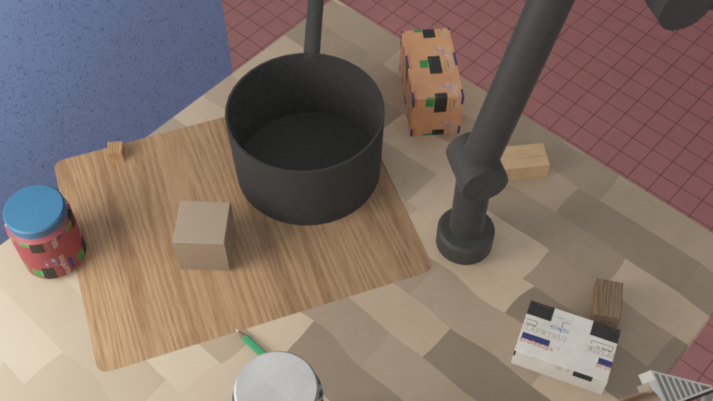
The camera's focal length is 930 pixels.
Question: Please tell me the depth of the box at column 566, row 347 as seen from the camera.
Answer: 1058 millimetres

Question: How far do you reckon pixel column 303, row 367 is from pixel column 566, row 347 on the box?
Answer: 325 millimetres

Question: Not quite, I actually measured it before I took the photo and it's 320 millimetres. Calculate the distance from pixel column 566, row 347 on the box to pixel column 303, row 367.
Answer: 320 millimetres

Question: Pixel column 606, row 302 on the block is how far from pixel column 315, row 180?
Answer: 369 millimetres

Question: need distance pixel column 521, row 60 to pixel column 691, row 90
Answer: 1591 millimetres

